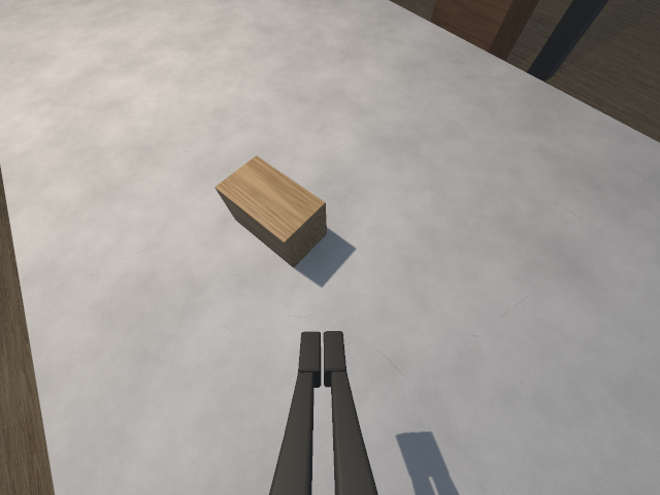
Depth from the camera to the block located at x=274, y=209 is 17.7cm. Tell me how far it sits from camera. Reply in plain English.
The answer is 17.7cm.

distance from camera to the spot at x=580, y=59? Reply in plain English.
162.2cm from the camera.

